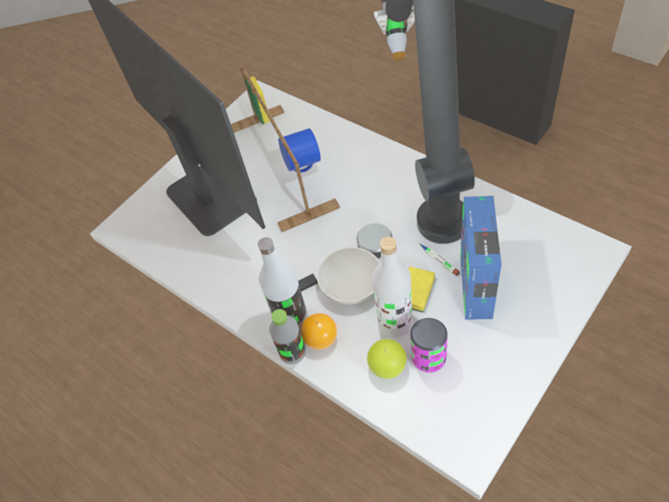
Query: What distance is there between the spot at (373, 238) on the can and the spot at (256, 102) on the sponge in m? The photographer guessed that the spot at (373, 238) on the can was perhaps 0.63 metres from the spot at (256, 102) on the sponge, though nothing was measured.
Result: ~0.5 metres
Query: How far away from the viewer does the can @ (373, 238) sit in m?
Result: ~1.55 metres
